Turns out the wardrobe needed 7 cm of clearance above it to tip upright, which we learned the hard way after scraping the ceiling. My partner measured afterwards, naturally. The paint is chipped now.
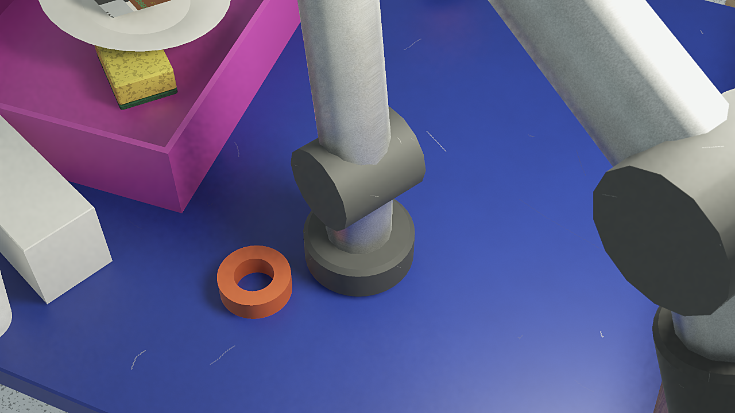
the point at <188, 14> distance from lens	96 cm
